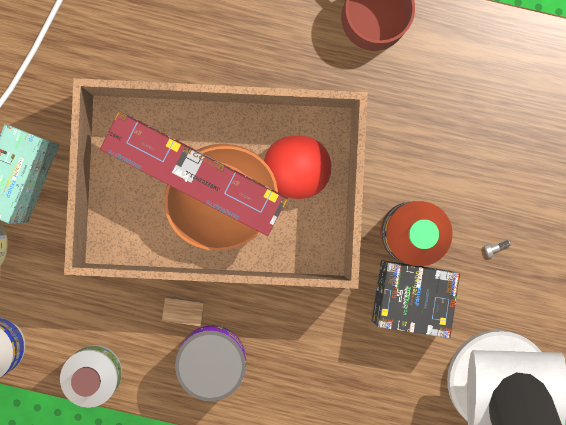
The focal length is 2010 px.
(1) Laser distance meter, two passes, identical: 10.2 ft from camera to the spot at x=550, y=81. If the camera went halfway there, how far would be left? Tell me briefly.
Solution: That would be 5.1 ft.
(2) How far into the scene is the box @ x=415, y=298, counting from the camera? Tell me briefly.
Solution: The camera is 9.6 ft from the box @ x=415, y=298.
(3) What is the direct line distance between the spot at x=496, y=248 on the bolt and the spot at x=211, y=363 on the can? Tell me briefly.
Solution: It comes to 1.6 ft.
